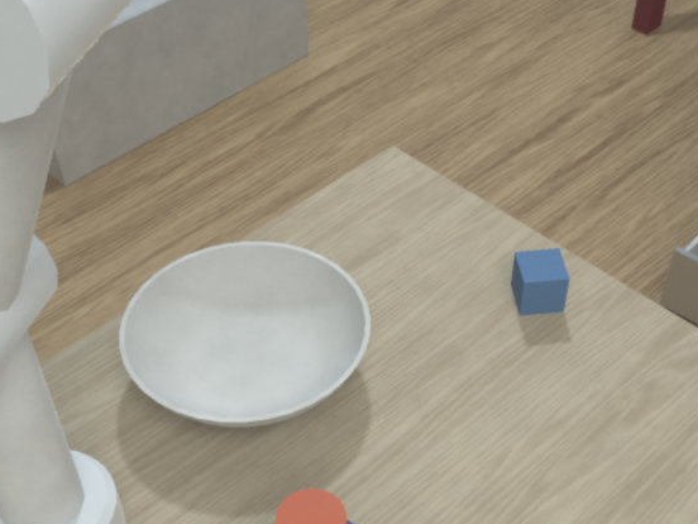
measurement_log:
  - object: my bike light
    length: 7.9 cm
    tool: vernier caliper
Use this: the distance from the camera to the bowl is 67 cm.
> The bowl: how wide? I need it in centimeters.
14.6 cm
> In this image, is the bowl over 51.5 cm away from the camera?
yes
